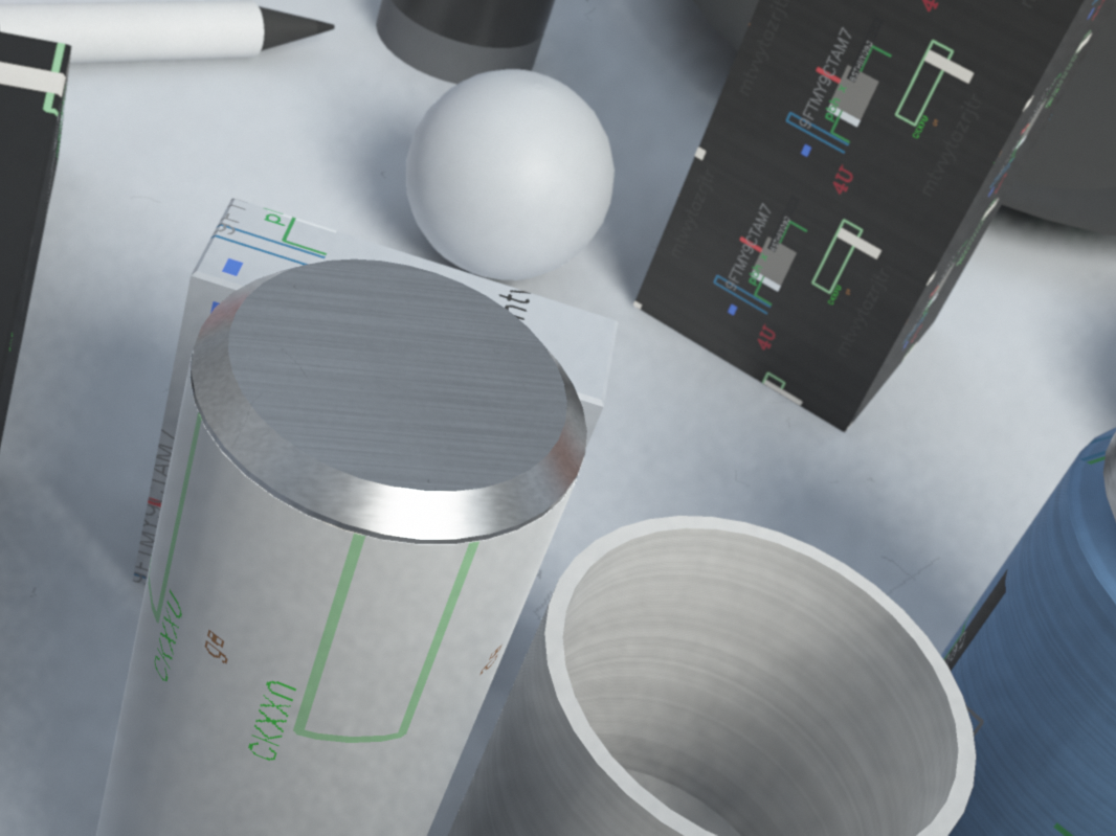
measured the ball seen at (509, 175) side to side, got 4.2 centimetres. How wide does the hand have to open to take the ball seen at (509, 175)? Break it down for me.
True span = 4.2 cm (your figure)
Answer: 4.2 cm
